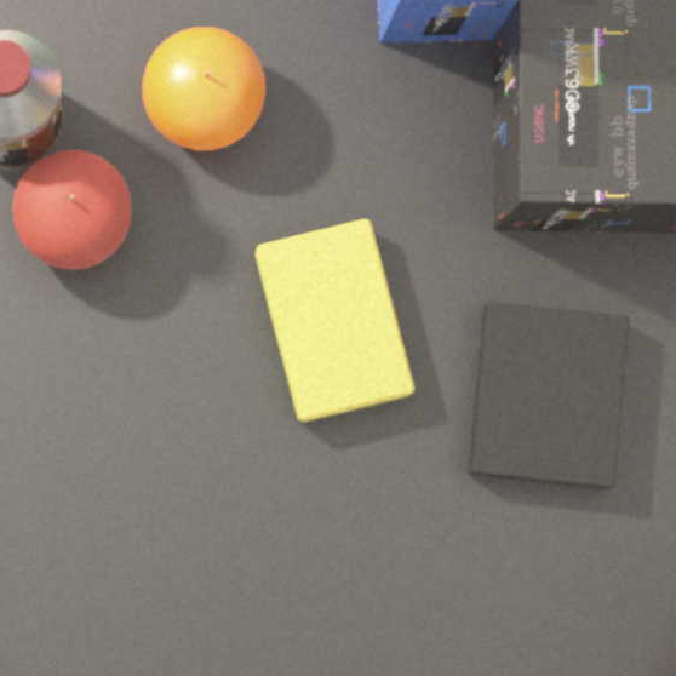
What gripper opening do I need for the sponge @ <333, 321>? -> Around 0.07 m.
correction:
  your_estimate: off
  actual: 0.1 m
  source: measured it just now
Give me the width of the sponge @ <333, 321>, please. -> 0.1 m.
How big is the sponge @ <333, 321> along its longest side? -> Around 0.15 m.
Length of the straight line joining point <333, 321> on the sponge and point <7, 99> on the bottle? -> Around 0.34 m.
